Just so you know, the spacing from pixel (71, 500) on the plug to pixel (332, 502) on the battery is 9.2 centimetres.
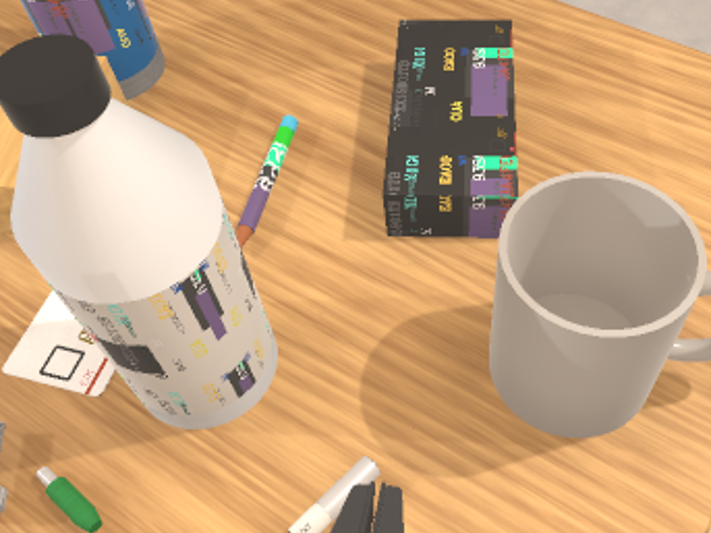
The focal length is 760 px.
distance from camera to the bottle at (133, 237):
20.7 centimetres
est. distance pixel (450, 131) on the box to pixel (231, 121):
12.1 centimetres
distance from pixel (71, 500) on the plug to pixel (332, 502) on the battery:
9.2 centimetres
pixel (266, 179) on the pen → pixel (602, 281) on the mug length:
15.8 centimetres
